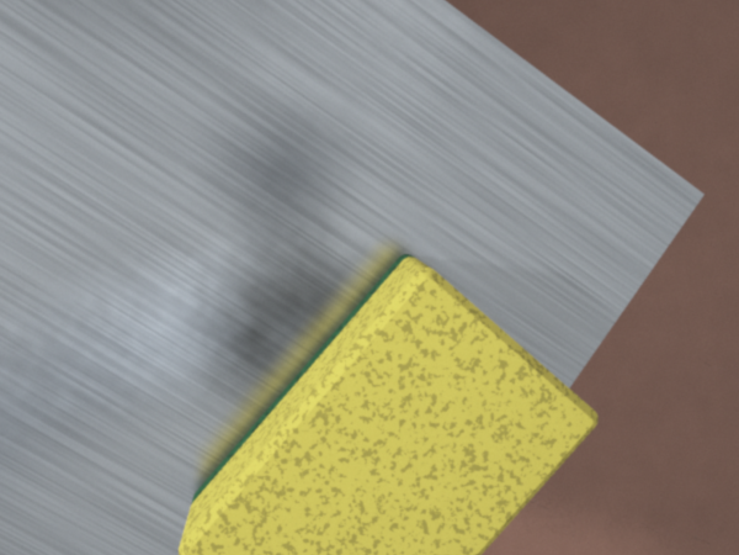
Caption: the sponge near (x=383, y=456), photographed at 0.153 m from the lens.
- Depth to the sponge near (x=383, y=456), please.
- 0.153 m
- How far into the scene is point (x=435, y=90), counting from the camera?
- approx. 0.172 m
